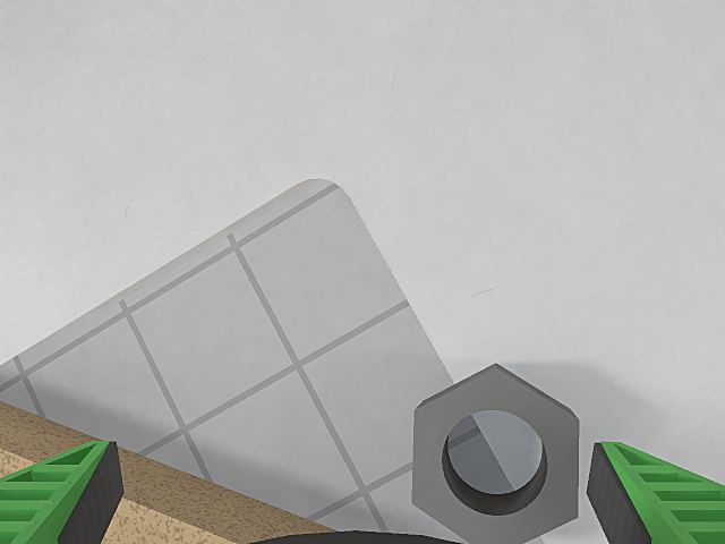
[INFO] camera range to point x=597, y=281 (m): 0.181
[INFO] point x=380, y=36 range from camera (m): 0.197
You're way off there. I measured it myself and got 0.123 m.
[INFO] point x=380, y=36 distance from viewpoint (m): 0.123
